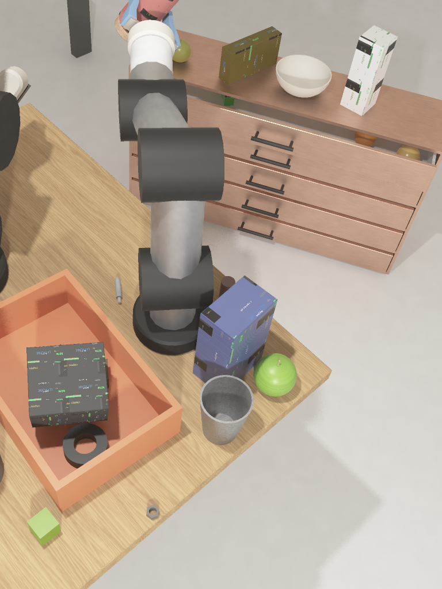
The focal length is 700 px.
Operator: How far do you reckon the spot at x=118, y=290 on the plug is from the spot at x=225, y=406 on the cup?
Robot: 277 mm.
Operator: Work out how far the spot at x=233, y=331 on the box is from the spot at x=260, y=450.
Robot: 952 mm.
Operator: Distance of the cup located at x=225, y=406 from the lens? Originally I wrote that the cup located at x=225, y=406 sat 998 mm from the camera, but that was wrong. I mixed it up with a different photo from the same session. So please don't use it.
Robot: 1042 mm.
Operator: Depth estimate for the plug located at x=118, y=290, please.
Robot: 1166 mm.
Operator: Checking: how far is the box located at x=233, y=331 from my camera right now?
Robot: 955 mm.
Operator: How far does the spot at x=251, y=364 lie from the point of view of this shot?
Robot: 1096 mm.
